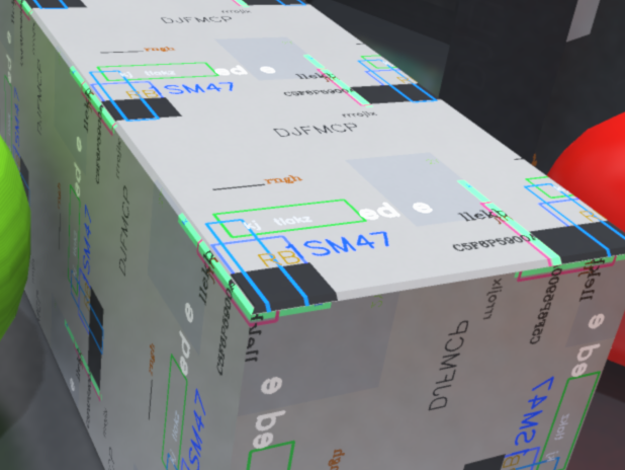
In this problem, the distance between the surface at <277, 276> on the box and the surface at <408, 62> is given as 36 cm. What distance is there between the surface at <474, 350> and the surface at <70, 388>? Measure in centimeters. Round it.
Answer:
approximately 12 cm
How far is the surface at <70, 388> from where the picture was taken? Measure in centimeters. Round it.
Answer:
approximately 24 cm
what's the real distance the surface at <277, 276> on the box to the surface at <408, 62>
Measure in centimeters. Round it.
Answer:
36 cm
